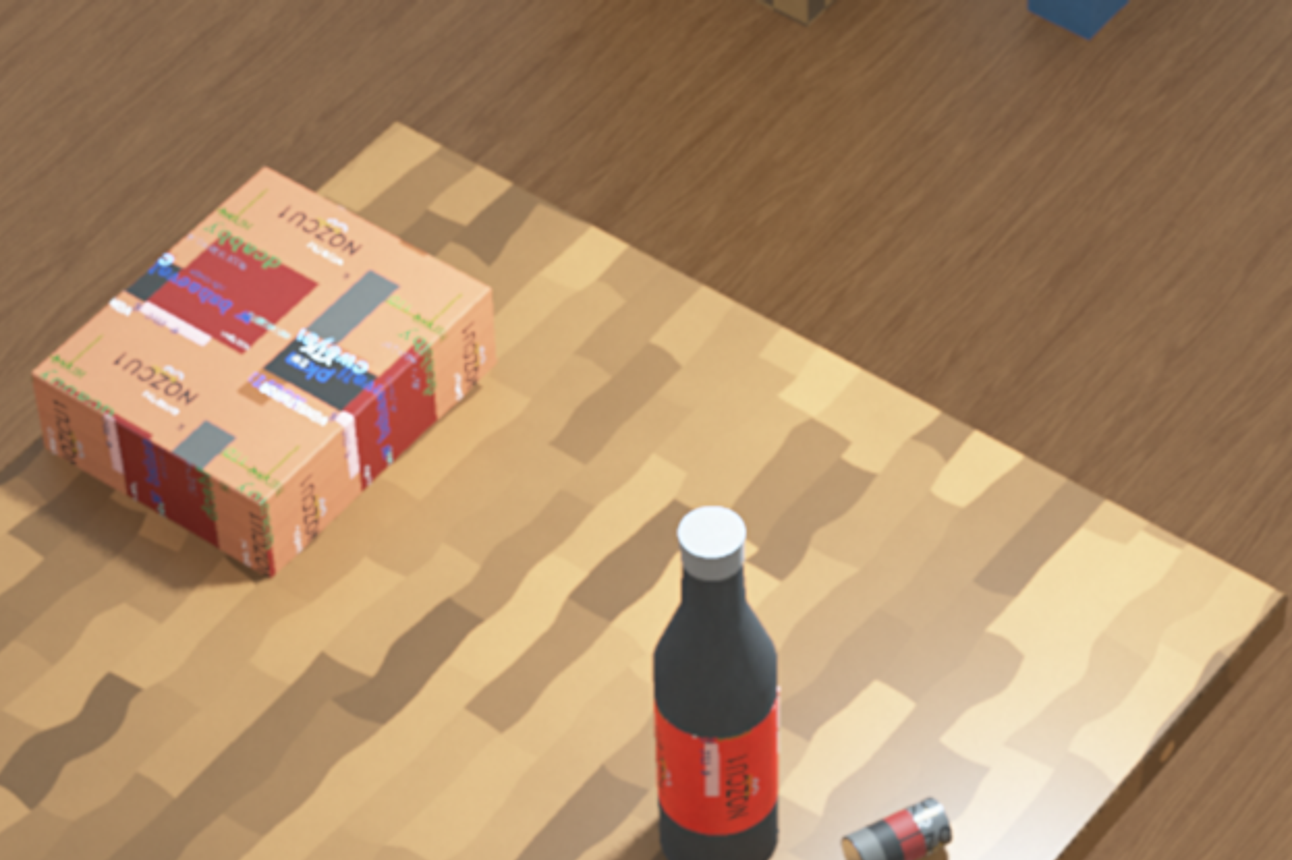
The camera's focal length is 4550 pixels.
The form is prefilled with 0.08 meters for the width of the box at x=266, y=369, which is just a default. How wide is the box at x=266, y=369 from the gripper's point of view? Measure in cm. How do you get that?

Distance from the camera ≈ 241.9 cm
Endpoints: (129, 496), (399, 239)
Size in pixels = √((399 - 129)² + (496 - 239)²) = 373 px
Actual size = distance from the camera × size in pixels / focal length = 241.9 × 373 / 4550 = 19.8 cm
